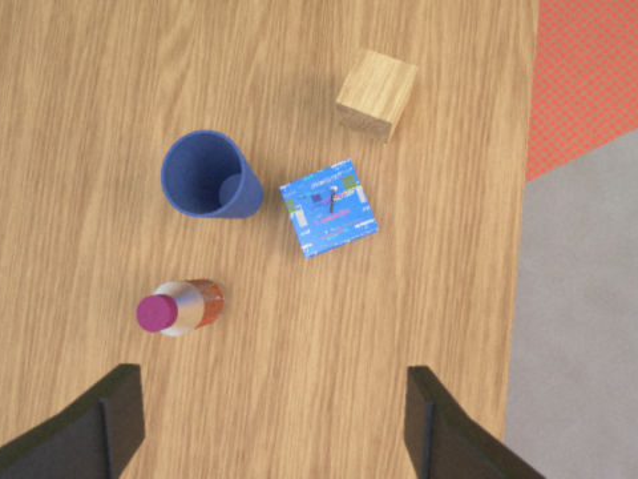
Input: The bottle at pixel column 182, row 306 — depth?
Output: 296 mm
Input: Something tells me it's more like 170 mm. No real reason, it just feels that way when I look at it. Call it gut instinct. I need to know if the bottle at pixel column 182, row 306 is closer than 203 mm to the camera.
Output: no
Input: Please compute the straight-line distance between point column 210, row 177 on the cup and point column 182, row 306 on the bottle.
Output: 139 mm
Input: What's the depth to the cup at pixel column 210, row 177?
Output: 362 mm
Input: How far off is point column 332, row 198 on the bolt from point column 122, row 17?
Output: 352 mm
